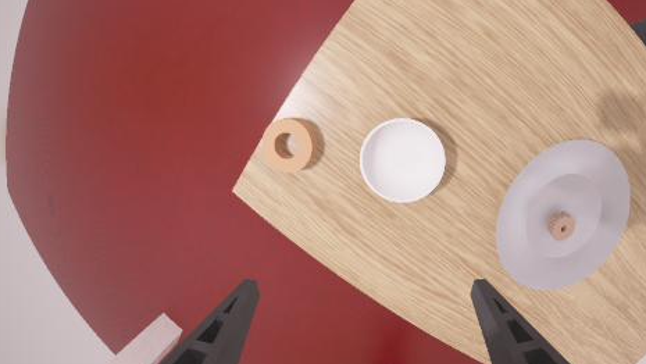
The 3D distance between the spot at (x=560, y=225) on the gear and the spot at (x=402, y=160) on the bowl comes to 218 millimeters.
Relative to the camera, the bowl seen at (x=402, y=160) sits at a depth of 333 millimeters.
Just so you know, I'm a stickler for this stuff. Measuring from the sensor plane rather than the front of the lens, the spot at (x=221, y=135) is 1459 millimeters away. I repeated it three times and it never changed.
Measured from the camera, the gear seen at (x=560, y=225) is 279 millimeters away.
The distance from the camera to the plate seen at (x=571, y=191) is 279 millimeters.
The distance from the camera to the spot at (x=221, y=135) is 1459 millimeters.
